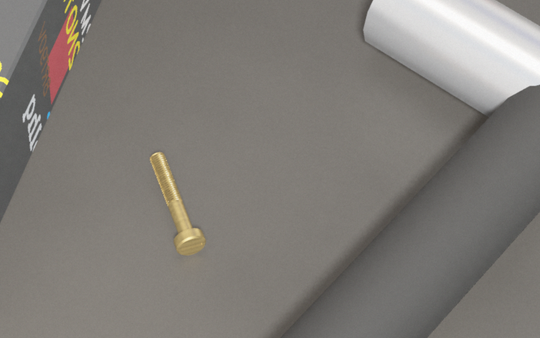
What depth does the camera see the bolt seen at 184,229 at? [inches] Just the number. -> 18.7
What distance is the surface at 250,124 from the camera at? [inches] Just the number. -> 19.8
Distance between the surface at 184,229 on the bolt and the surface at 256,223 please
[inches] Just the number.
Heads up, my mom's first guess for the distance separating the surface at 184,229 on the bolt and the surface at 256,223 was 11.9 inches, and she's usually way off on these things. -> 0.8
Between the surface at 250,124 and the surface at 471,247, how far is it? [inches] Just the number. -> 3
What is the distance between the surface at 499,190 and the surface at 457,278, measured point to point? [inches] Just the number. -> 1
